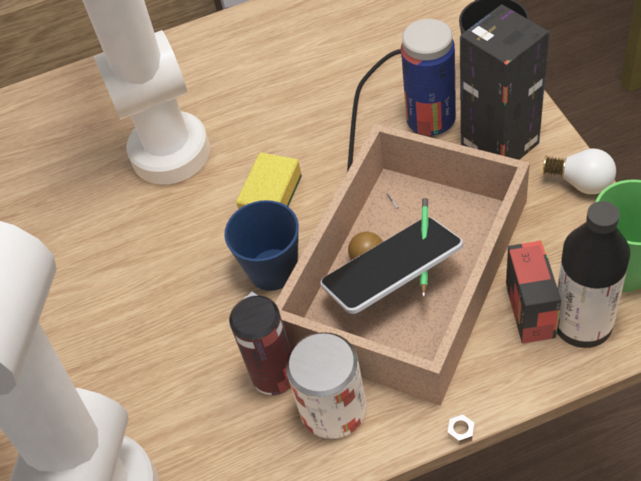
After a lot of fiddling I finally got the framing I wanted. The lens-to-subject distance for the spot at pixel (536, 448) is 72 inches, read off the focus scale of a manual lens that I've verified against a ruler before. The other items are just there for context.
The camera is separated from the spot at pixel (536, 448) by 72 inches.
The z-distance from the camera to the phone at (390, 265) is 42.8 inches.
